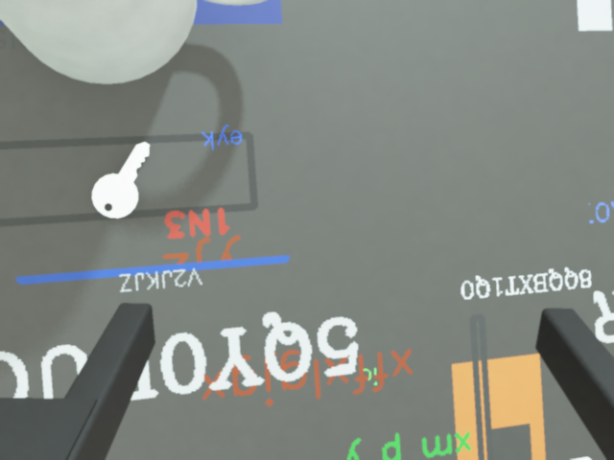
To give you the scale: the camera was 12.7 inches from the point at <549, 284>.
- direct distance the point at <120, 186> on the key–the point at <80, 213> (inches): 0.9
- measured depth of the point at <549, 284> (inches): 12.7
